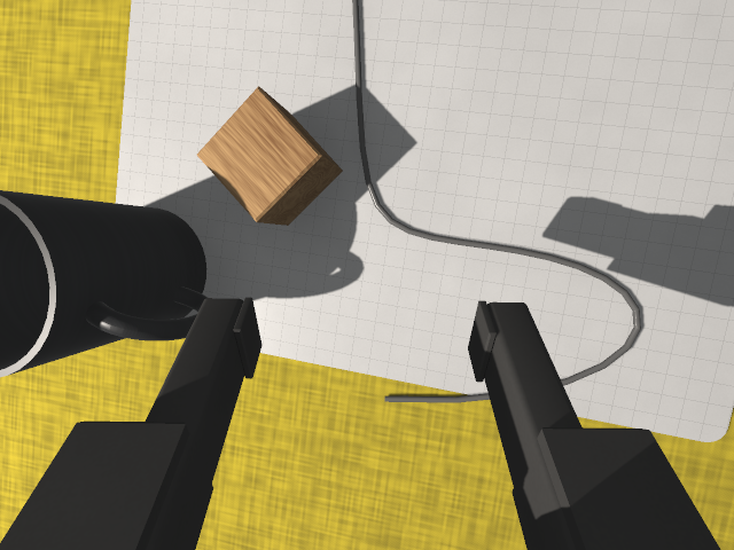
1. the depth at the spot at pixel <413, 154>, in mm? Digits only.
242
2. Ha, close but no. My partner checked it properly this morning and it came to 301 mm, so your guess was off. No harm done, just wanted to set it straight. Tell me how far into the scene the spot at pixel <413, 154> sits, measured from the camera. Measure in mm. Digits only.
301
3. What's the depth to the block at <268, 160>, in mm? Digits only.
258
